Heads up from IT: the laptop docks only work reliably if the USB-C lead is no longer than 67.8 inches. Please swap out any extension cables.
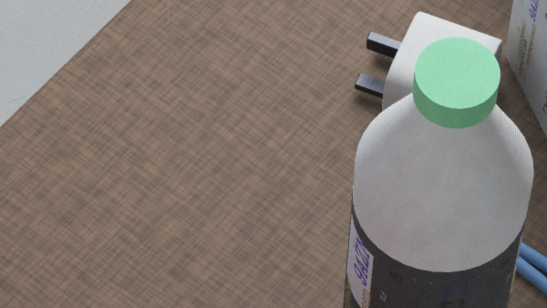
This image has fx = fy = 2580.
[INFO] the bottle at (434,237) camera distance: 37 inches.
